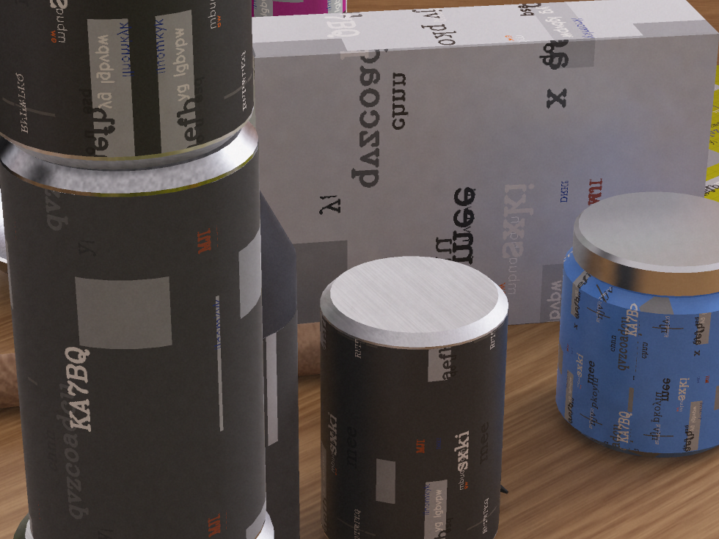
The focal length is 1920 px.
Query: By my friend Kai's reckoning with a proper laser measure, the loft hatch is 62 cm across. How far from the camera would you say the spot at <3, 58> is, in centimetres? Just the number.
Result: 45.7
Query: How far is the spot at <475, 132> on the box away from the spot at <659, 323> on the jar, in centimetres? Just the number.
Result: 15
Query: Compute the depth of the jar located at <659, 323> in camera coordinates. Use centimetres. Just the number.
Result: 81.3
